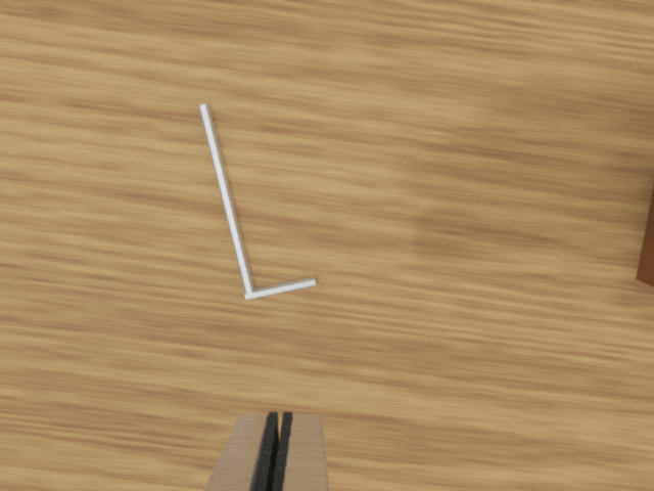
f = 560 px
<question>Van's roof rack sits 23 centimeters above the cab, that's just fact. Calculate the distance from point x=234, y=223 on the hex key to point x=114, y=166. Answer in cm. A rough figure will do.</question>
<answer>5 centimeters</answer>
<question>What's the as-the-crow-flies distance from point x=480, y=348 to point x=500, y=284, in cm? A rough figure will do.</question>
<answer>3 centimeters</answer>
